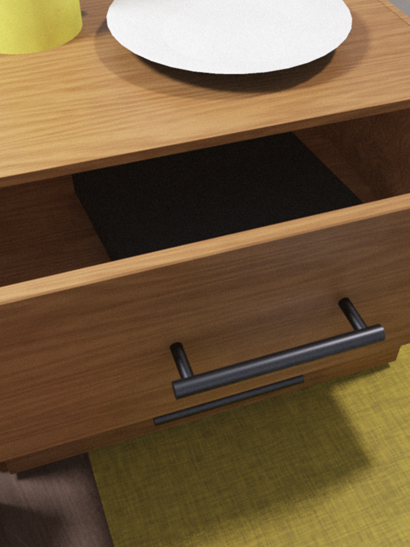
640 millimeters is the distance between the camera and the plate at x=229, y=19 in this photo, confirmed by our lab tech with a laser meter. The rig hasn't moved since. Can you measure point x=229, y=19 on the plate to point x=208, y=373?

Around 370 millimeters.

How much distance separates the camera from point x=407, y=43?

Around 616 millimeters.

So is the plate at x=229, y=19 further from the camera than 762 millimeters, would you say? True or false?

False.

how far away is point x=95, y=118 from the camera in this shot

Around 525 millimeters.

